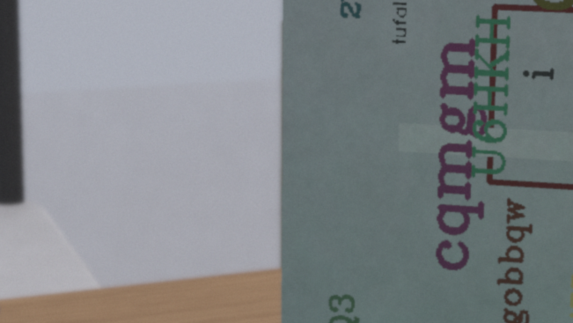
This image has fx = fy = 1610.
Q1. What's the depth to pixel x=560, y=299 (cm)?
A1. It's about 24.3 cm away.

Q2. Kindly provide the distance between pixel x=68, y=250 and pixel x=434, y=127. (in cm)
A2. Around 112.6 cm.

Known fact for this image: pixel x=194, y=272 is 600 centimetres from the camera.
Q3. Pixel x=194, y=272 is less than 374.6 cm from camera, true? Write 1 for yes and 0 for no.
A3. 0

